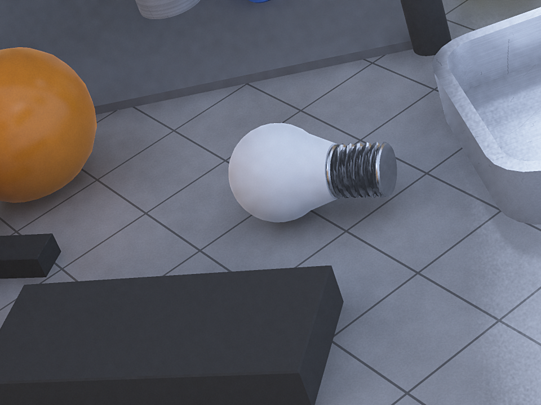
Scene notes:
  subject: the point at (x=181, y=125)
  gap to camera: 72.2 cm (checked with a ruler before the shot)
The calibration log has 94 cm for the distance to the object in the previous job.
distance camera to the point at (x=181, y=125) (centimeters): 72.2
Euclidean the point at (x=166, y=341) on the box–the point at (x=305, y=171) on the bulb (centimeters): 10.1
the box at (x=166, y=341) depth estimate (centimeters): 55.1
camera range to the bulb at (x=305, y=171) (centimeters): 59.9
